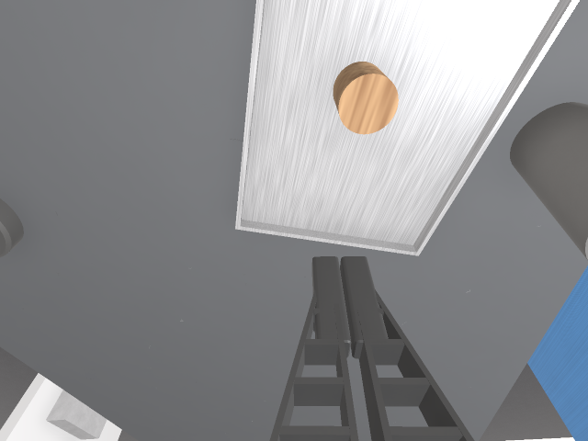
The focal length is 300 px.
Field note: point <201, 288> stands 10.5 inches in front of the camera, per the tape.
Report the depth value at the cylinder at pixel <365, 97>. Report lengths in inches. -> 5.4 inches
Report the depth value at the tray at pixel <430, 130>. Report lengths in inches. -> 6.9 inches
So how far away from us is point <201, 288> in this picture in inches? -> 10.5 inches
